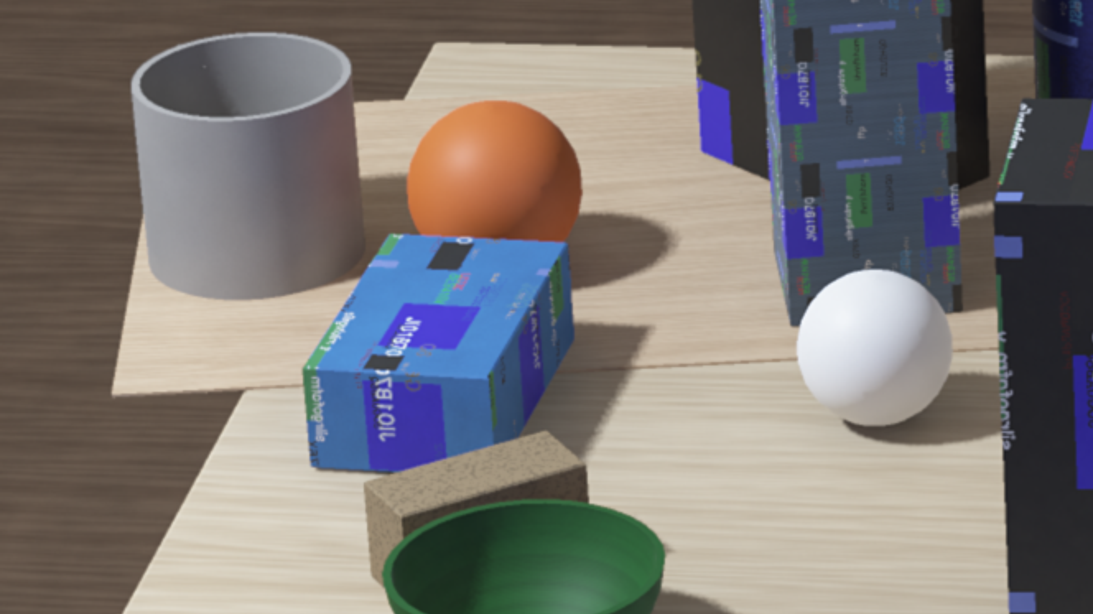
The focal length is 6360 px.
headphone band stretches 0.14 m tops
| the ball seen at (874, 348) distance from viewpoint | 2.29 m |
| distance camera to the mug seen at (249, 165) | 2.42 m |
